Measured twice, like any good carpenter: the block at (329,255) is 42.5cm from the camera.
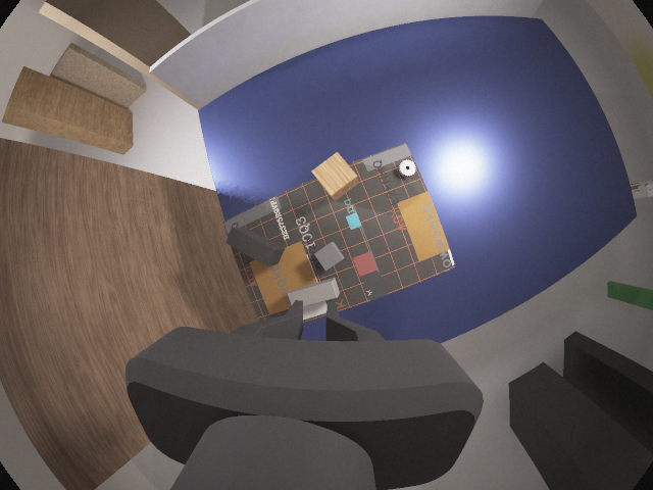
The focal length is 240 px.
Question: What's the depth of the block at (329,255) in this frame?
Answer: 42.5cm from the camera.

